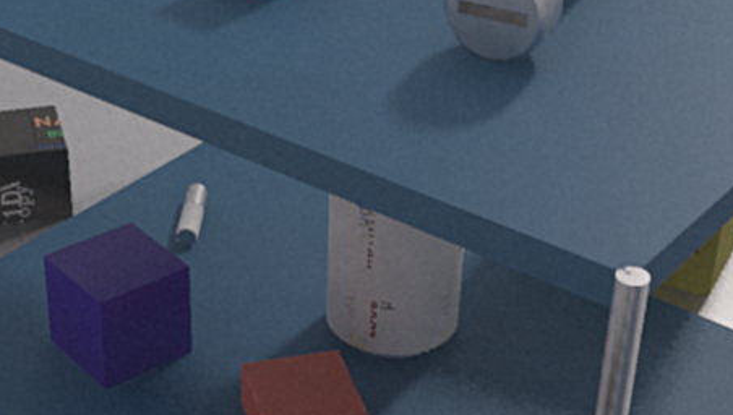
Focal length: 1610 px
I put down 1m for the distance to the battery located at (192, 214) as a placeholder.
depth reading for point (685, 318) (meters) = 0.76
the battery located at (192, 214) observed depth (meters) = 0.804
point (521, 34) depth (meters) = 0.559
